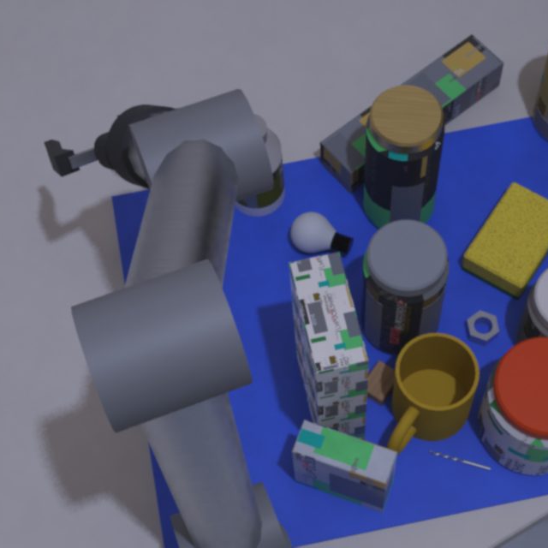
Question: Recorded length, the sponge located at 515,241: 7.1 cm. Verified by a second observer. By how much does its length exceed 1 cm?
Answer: 6.1 cm

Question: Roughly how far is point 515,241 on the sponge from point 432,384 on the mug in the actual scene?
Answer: around 11.1 cm

